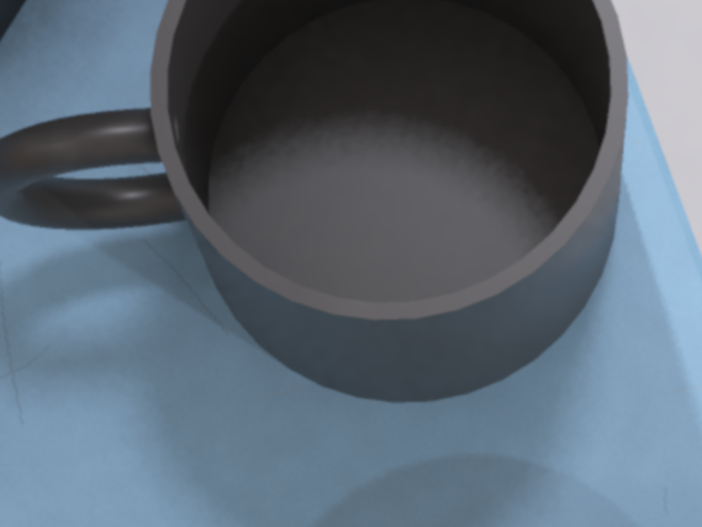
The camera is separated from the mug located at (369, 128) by 0.775 meters.
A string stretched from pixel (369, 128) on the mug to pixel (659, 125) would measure 0.886 meters.
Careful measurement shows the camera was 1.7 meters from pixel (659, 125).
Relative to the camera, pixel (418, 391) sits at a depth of 0.778 meters.
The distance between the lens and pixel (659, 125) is 1.7 meters.
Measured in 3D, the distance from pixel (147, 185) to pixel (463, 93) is 0.07 meters.
